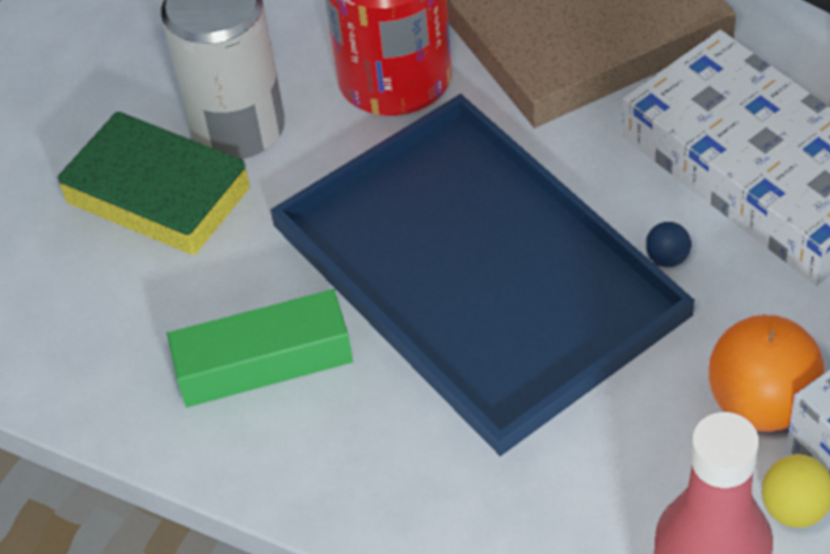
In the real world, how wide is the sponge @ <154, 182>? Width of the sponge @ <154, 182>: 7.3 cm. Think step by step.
True span ~ 7.3 cm (your figure)
So the width is 7.3 cm.
